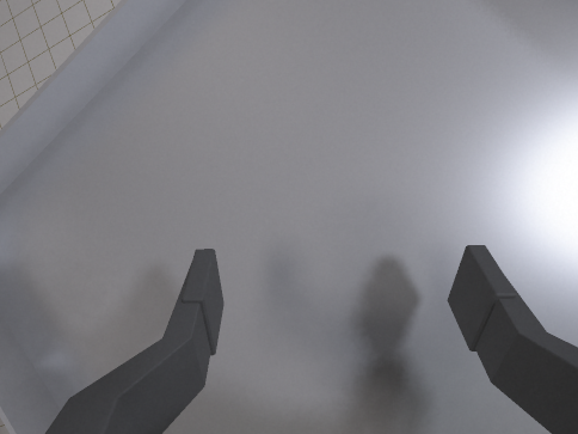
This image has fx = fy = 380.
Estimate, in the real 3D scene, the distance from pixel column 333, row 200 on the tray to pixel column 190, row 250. 2.5 in.
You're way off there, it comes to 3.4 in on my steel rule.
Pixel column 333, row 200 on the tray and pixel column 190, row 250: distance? 3.4 in.
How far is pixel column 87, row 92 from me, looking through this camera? 9.1 in.
